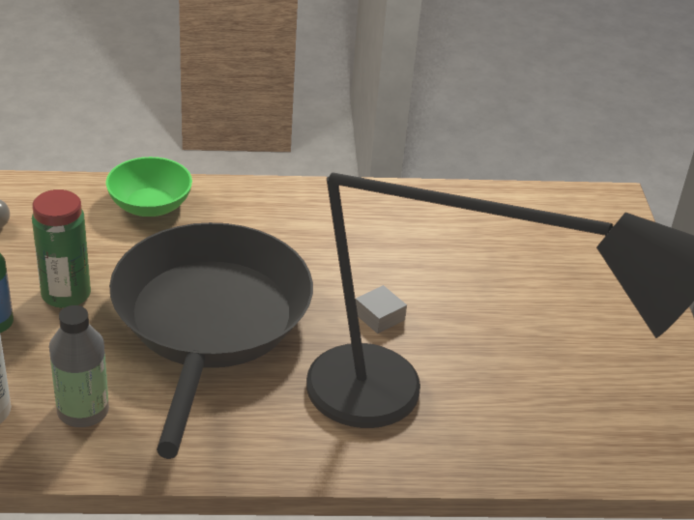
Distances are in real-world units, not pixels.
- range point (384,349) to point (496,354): 13.7cm
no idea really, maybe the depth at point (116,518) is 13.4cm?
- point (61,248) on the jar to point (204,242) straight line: 20.4cm
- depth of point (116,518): 225cm
